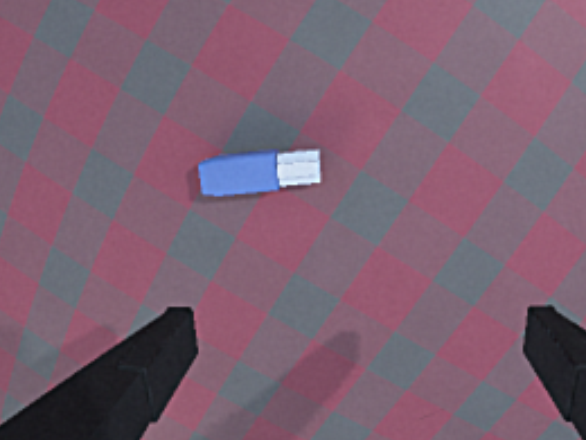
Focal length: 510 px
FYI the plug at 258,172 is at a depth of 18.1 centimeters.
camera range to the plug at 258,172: 18.1 centimeters
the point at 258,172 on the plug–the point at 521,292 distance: 11.7 centimeters
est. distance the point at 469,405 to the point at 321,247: 10.1 centimeters
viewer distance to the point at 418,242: 19.4 centimeters
